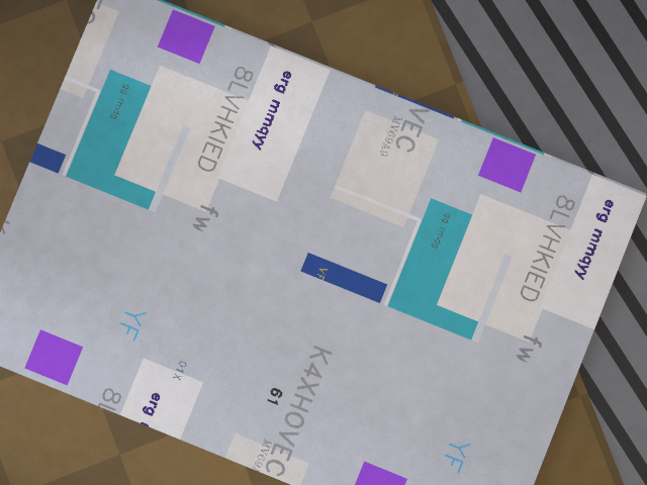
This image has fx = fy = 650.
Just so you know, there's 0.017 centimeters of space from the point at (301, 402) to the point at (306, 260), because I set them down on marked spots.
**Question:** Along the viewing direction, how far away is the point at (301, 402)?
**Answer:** about 20.3 centimeters

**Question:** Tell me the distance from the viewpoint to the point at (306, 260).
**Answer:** about 20.4 centimeters

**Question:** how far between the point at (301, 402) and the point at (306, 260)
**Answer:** That 0.017 centimeters doesn't fit this picture. I'd estimate 4.5 centimeters.

